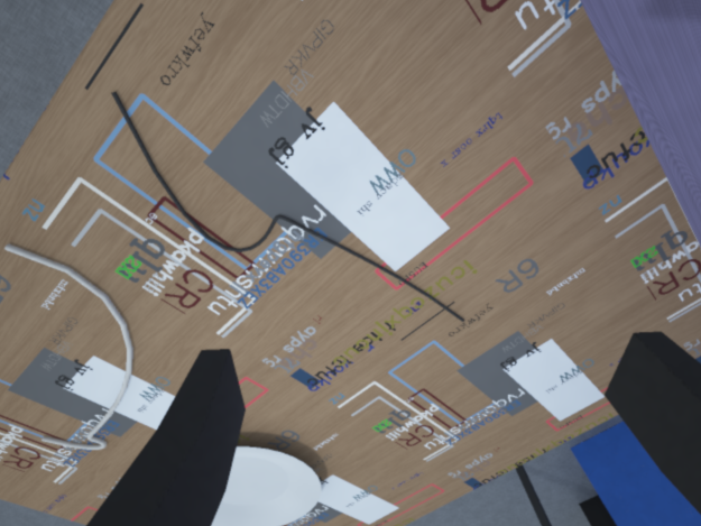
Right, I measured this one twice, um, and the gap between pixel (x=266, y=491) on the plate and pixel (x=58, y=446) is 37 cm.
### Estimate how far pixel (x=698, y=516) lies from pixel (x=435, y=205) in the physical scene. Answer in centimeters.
242.9

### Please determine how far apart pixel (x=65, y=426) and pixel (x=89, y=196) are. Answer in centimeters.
42.3

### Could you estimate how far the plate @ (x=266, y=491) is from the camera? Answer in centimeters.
74.7

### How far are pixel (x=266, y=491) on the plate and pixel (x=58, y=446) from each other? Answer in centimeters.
37

